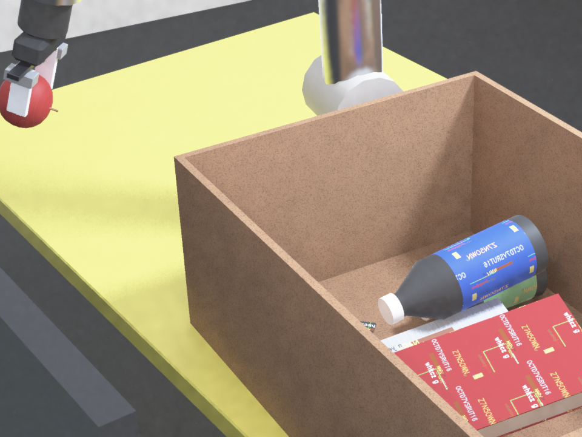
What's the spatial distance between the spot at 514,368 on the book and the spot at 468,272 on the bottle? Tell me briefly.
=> Straight line: 0.14 m.
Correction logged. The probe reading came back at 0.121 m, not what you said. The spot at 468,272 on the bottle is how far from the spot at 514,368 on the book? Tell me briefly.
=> According to the information above, 0.121 m.
